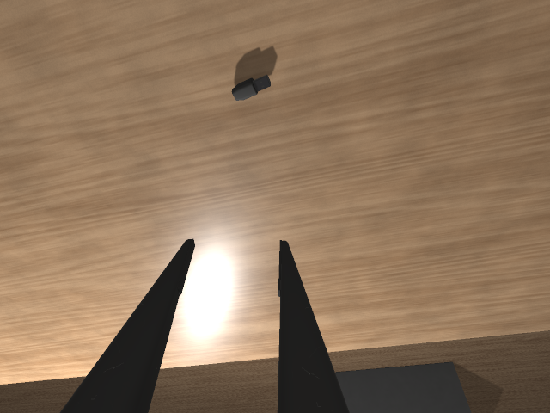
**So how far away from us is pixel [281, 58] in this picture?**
10.1 inches.

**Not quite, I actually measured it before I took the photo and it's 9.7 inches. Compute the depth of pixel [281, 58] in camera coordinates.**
9.7 inches.

